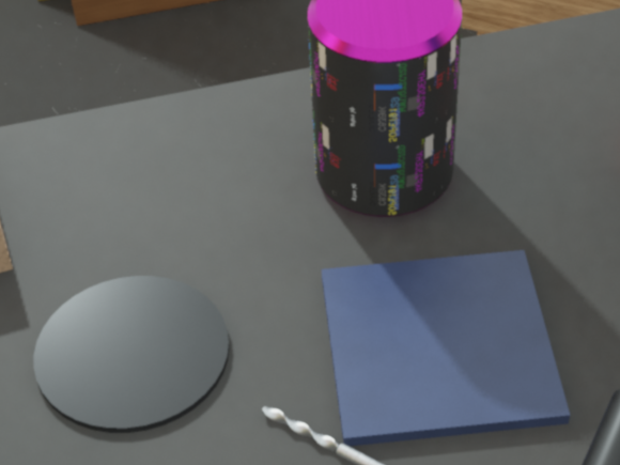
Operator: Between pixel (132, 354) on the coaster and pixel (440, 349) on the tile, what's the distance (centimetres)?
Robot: As the crow flies, pixel (132, 354) on the coaster to pixel (440, 349) on the tile is 14.7 centimeters.
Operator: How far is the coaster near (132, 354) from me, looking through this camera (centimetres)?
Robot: Relative to the camera, the coaster near (132, 354) sits at a depth of 61.2 centimeters.
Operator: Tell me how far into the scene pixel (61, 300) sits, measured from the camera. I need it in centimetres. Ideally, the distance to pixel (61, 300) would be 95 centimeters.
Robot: Seen from the camera, pixel (61, 300) lies at a depth of 64.3 centimeters.
